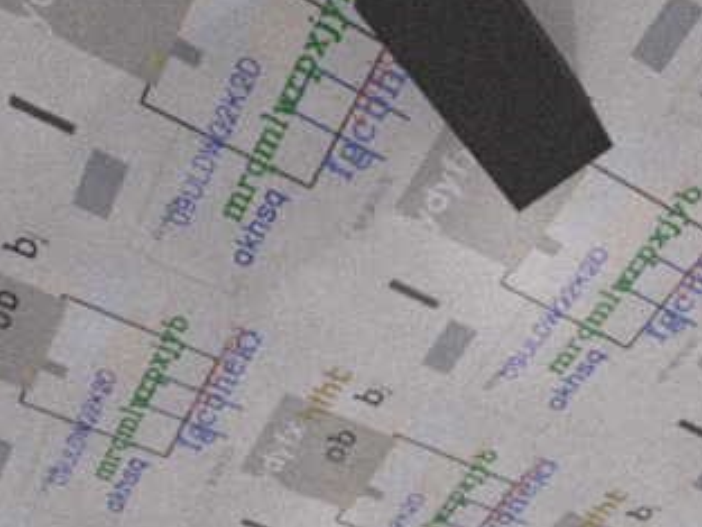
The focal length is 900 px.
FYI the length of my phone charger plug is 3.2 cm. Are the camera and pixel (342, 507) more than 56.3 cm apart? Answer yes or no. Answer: no
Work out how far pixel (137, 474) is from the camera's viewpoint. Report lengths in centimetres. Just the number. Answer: 42.9
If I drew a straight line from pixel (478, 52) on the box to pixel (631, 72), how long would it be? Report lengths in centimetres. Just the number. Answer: 9.1
